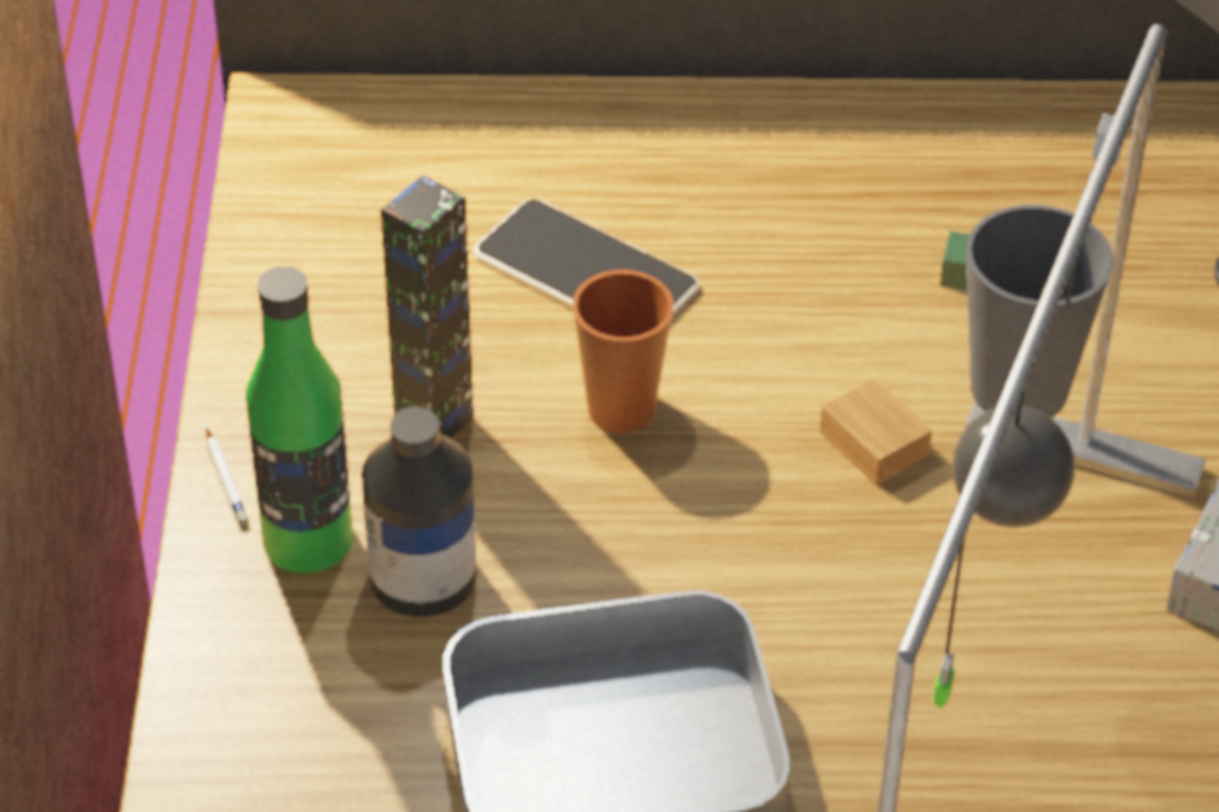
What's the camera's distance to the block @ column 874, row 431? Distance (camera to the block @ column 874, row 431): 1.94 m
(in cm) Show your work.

Depth = 194.0 cm (as stated)
No estimate is needed, so the answer is 194.0 cm.
